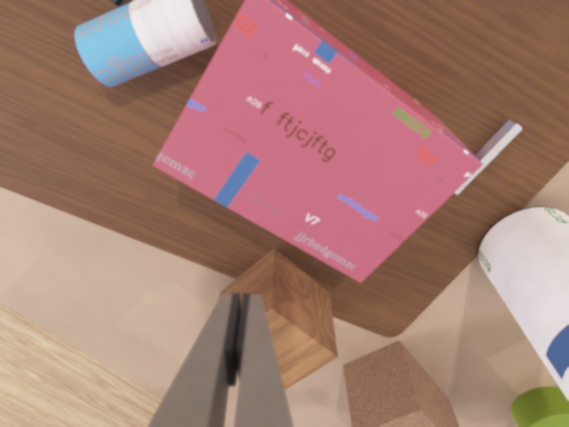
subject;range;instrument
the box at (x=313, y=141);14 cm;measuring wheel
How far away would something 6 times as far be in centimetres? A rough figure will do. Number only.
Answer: 84
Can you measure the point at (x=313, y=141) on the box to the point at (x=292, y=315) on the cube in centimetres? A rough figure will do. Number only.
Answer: 10
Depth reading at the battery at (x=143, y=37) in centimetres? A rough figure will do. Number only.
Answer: 15
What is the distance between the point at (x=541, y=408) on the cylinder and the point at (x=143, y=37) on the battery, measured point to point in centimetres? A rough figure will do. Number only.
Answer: 35
